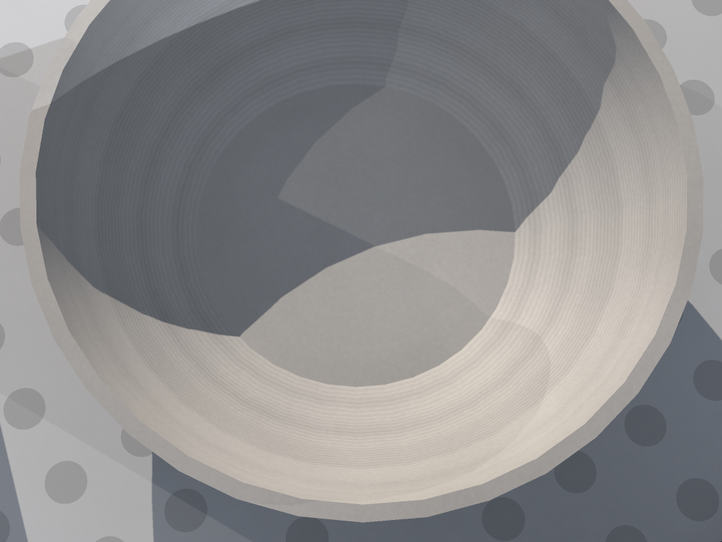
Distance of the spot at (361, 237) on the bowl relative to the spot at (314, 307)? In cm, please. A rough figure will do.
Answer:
~2 centimeters
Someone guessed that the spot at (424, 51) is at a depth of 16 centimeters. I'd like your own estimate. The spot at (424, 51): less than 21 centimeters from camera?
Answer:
No
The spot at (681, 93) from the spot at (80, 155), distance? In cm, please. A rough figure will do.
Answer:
~12 centimeters
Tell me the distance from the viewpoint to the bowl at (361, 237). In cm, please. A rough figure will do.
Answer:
~25 centimeters
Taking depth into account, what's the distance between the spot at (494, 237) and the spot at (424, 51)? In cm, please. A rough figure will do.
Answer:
~4 centimeters
